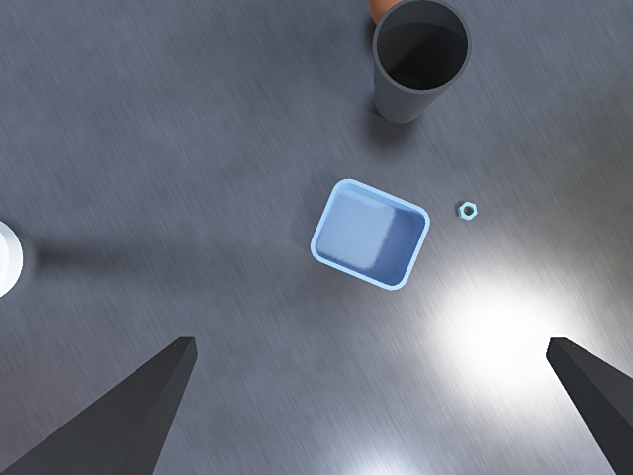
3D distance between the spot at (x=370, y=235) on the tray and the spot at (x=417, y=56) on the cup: 176 mm
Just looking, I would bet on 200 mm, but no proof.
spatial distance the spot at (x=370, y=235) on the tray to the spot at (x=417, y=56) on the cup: 176 mm
